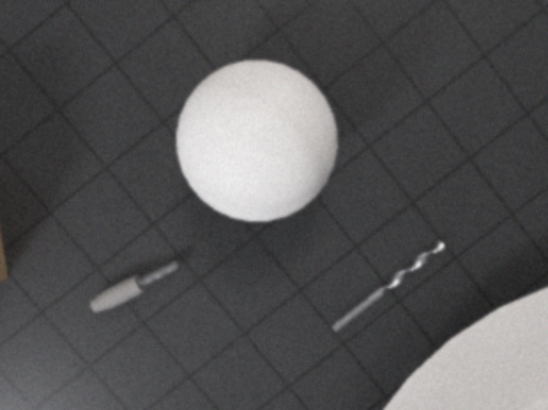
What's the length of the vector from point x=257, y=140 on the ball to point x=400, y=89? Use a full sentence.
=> In the real scene, point x=257, y=140 on the ball and point x=400, y=89 are separated by 8.1cm, point to point.
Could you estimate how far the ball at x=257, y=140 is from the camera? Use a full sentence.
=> The distance from the camera to the ball at x=257, y=140 is 18.8cm.
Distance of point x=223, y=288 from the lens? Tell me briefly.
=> The distance between the lens and point x=223, y=288 is 25.4cm.
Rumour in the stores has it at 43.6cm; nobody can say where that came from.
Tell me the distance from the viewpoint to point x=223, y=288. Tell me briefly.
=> The depth of point x=223, y=288 is 25.4cm.
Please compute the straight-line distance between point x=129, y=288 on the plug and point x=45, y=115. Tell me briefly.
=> Point x=129, y=288 on the plug and point x=45, y=115 are 7.7cm apart.
